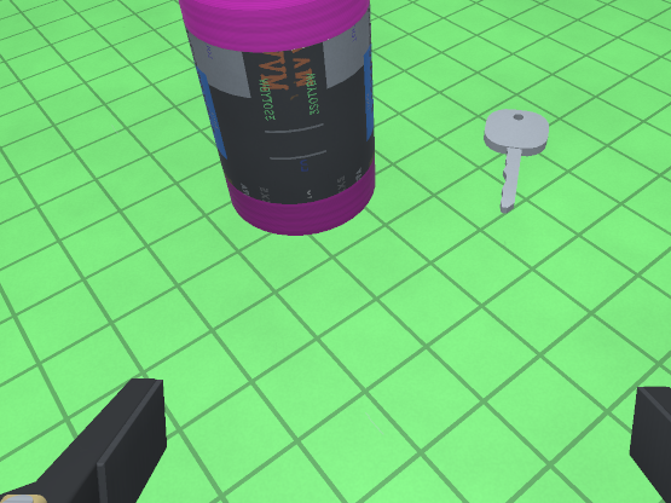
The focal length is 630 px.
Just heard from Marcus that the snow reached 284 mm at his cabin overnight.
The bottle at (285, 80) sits 171 mm from the camera.
